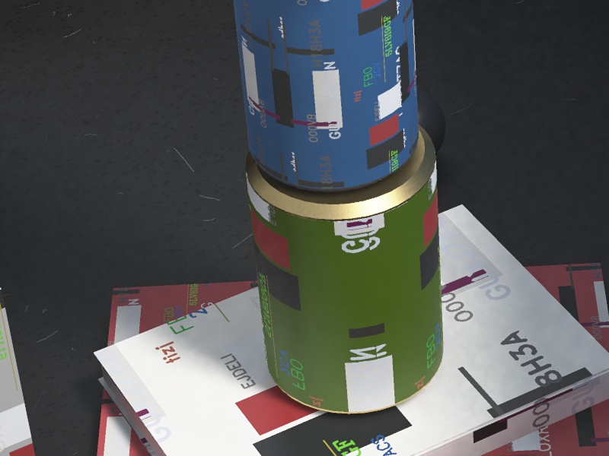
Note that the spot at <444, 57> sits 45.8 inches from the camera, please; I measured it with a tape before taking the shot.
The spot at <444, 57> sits 45.8 inches from the camera.
